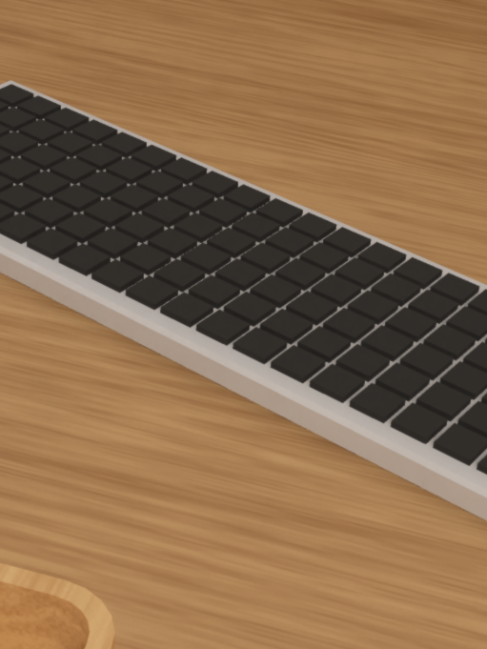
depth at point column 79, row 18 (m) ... 0.92
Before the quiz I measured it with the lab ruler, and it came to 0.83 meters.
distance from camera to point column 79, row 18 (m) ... 0.83
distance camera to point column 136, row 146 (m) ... 0.68
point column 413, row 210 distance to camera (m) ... 0.69
